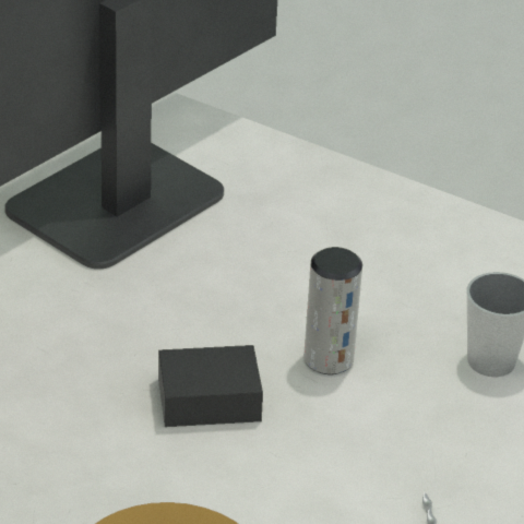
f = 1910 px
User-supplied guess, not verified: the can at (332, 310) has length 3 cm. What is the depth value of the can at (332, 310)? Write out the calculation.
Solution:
True span ≈ 13.9 cm
Edge pixels: (328, 374), (337, 246)
Span in pixels = √((337 − 328)² + (374 − 246)²) = 128 px
Distance = focal length × true span / span in pixels = 1910 × 13.9 / 128 = 207.4 cm
